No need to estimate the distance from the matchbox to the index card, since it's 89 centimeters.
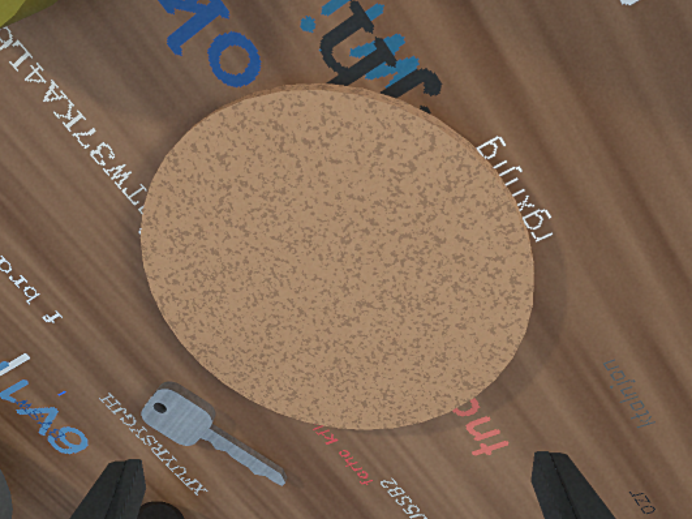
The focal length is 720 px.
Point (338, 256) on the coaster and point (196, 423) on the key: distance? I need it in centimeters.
7.4 cm
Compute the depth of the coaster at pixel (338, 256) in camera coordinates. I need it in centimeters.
16.3 cm
